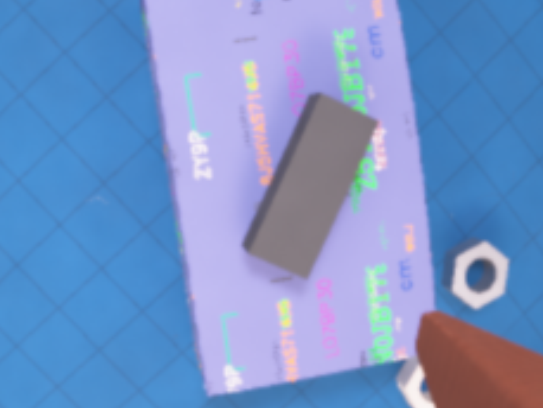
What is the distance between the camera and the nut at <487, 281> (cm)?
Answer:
41.5 cm
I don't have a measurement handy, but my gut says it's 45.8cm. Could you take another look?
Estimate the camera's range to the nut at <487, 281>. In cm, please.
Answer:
41.5 cm
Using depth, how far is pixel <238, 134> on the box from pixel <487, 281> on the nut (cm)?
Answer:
18.3 cm
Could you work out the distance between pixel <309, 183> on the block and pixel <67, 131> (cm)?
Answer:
14.1 cm
